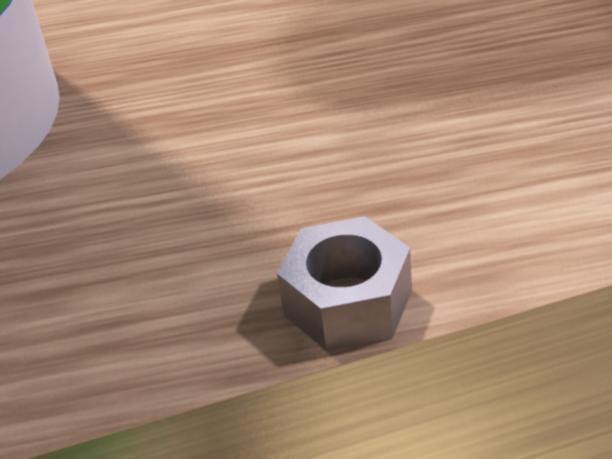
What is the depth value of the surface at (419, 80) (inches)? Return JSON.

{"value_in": 12.2}

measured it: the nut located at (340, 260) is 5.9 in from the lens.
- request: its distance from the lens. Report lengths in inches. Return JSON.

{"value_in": 5.9}

